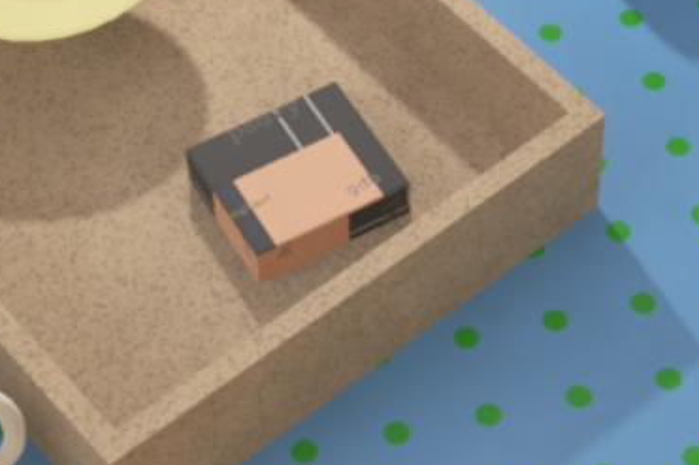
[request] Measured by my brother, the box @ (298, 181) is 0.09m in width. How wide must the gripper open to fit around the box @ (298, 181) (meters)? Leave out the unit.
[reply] 0.09
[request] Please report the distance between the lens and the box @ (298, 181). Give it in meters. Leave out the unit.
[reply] 1.24
